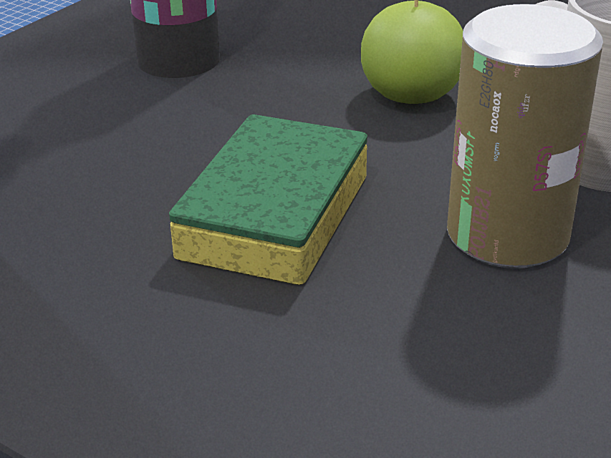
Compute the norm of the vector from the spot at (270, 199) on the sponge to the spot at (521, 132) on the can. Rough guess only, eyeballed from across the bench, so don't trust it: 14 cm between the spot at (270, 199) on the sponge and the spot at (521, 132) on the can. 13.4 cm
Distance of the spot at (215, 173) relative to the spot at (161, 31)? 18.7 cm
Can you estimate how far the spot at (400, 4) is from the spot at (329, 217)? 19.1 cm
